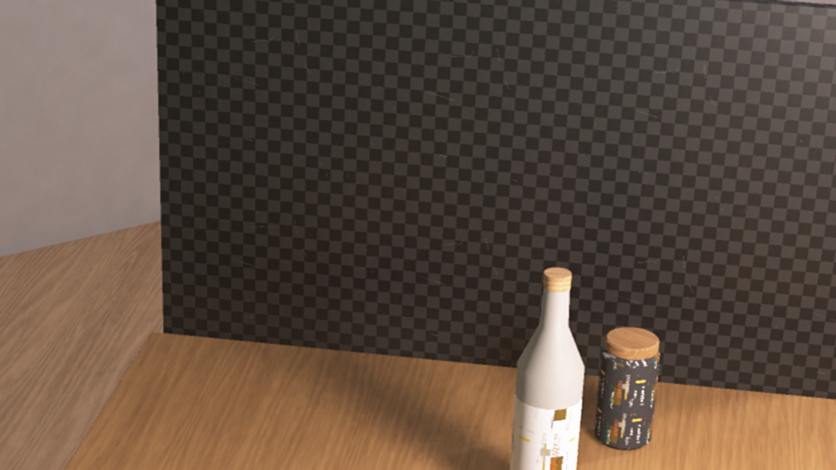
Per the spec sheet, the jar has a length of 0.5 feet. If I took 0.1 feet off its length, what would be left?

0.4 feet

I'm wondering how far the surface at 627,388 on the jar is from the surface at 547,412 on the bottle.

0.7 feet

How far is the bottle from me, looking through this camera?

7.4 feet

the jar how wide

0.2 feet

